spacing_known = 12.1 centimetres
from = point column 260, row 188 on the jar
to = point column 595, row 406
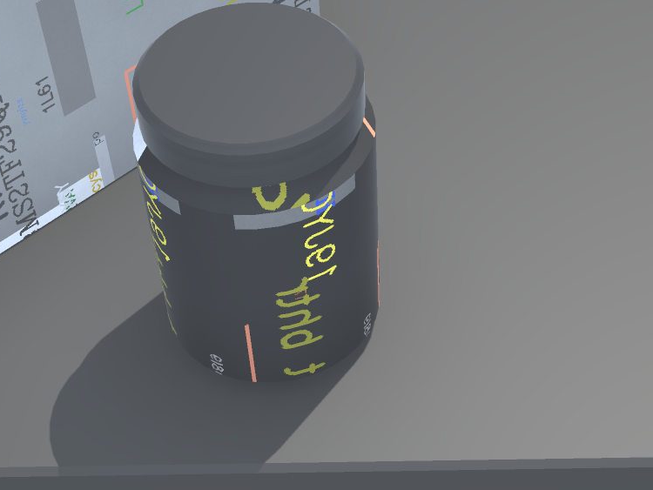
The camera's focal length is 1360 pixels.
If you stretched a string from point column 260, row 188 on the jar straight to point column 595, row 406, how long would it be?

12.1 centimetres

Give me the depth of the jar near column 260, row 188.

34 centimetres

